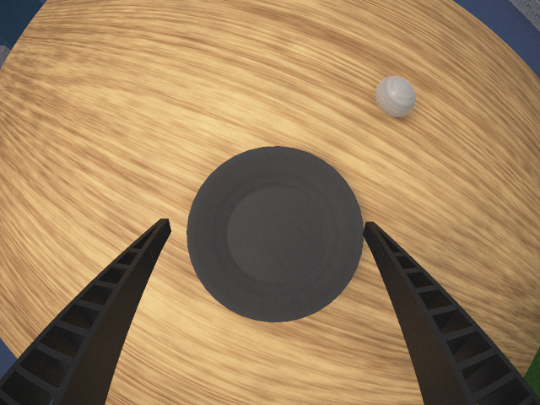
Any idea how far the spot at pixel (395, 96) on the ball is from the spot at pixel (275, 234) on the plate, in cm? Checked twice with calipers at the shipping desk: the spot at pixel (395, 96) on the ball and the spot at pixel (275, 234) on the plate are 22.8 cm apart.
22.8 cm
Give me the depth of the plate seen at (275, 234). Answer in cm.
29.5 cm
